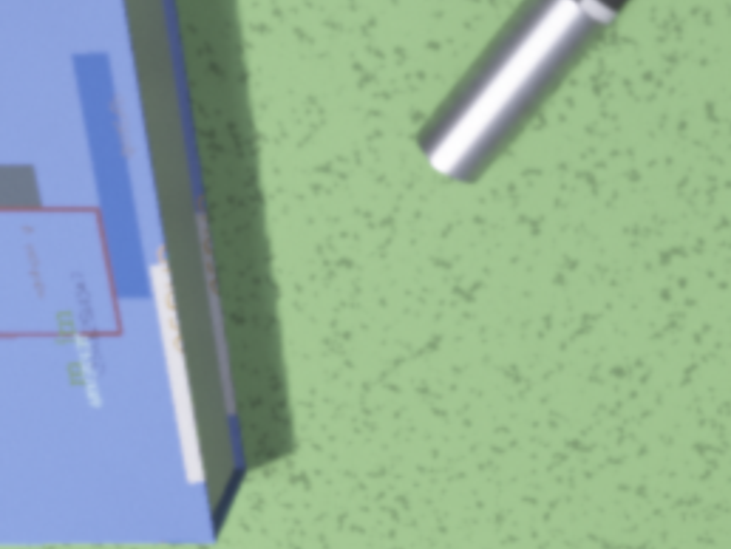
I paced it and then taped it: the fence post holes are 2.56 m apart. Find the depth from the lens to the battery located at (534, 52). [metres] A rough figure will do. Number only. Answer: 0.22
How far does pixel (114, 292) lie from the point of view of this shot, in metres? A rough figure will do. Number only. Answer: 0.24
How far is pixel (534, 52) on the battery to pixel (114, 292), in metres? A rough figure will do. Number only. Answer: 0.09
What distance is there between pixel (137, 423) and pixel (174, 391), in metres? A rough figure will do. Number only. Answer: 0.01
